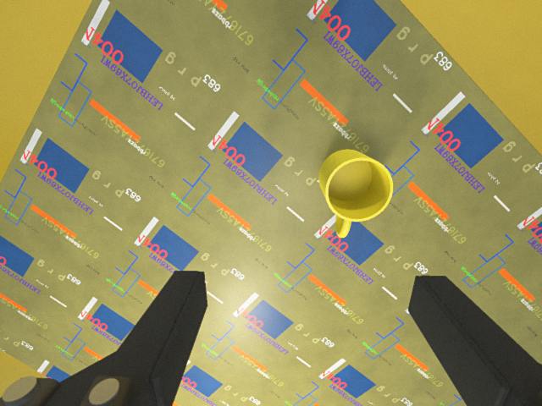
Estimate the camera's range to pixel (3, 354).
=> 141.2 cm.
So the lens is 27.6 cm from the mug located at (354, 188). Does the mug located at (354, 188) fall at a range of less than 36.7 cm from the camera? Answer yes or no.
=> Yes.
